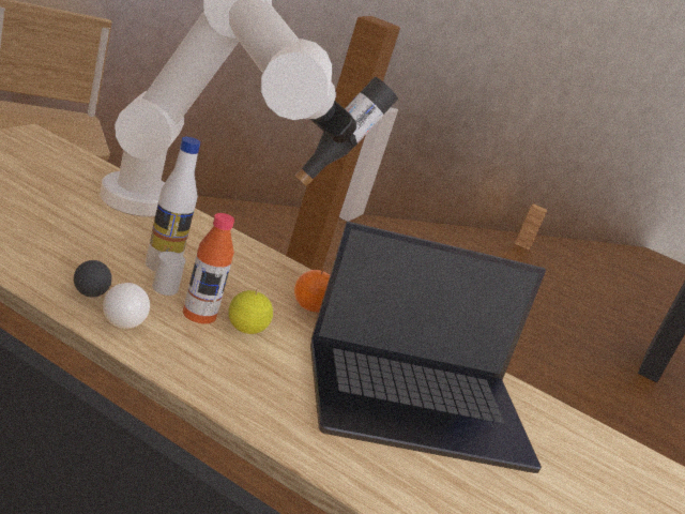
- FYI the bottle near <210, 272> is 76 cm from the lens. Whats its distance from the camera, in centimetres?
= 76
